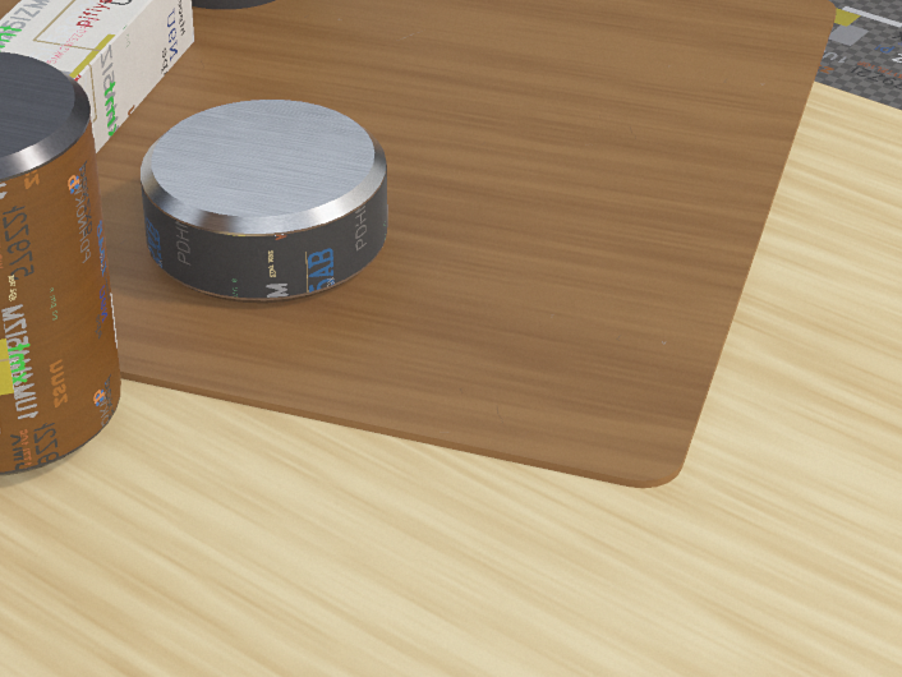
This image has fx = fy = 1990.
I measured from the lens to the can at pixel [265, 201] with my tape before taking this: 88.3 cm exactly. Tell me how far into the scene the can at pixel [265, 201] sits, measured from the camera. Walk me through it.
Distance = 88.3 cm (your figure)
So the depth is 88.3 cm.
